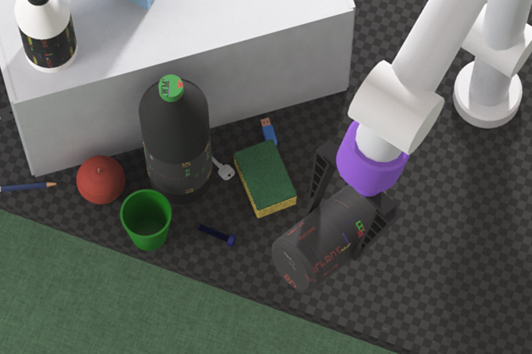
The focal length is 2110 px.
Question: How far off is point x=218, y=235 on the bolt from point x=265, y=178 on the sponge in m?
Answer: 0.1 m

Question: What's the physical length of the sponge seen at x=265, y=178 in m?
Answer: 0.09 m

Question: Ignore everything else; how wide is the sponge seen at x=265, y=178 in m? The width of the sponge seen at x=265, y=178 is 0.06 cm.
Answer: I think there's been a mix-up: it looks like 0.06 m, not 0.06 cm.

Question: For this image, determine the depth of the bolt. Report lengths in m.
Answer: 2.82 m

